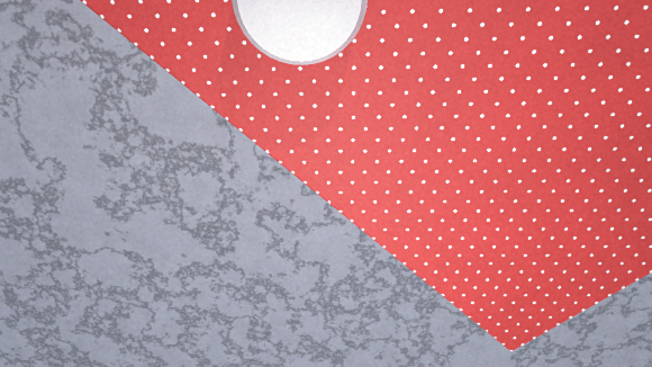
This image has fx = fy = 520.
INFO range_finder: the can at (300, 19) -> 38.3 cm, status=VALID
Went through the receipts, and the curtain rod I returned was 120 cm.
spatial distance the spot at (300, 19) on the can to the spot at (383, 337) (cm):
180.4
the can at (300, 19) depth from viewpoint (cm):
38.3
